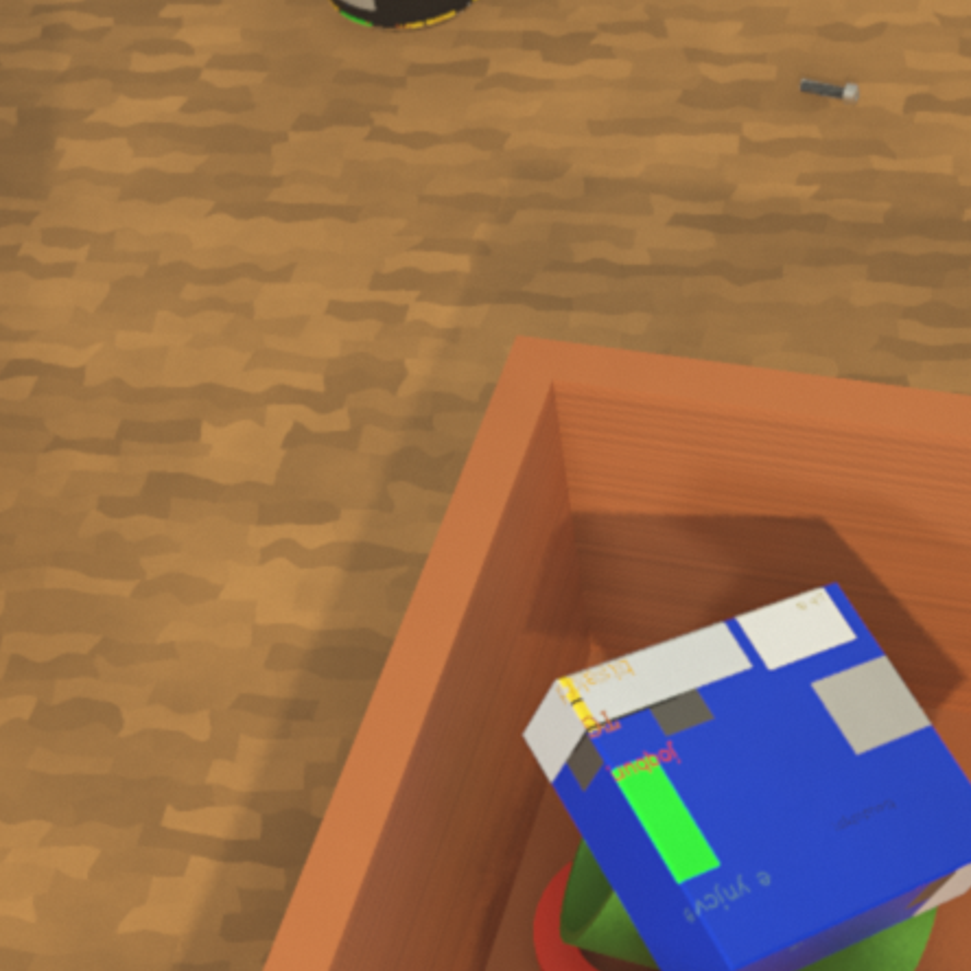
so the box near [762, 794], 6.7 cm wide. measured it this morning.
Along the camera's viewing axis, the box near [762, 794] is 40.3 cm out.
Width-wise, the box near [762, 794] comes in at 6.7 cm.
